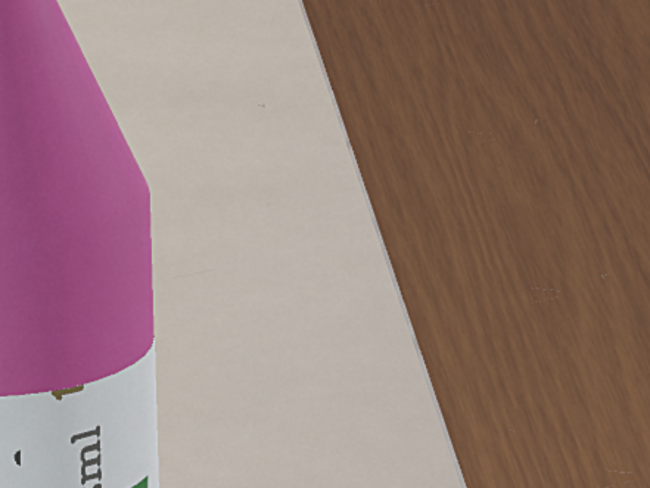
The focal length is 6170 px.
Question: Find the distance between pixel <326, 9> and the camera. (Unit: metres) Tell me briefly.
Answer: The range from the camera to pixel <326, 9> is 4.27 m.

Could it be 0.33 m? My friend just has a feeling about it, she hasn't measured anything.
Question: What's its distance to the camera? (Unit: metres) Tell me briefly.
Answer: The depth at pixel <326, 9> is 4.27 m.

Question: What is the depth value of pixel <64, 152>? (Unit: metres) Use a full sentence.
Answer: Seen from the camera, pixel <64, 152> lies at a depth of 1.42 m.

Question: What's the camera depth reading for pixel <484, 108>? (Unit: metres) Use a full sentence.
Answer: Seen from the camera, pixel <484, 108> lies at a depth of 4.05 m.

